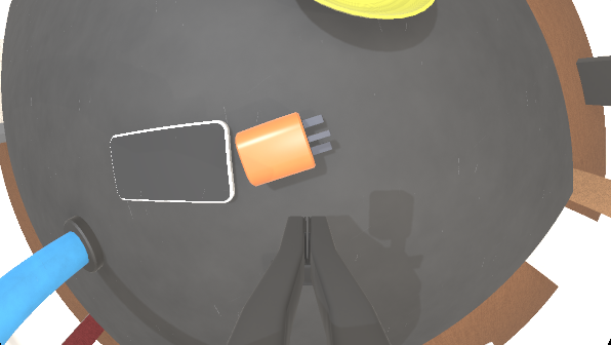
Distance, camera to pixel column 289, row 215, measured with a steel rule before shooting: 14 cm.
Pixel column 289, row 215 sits 14 cm from the camera.
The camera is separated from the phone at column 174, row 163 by 13 cm.
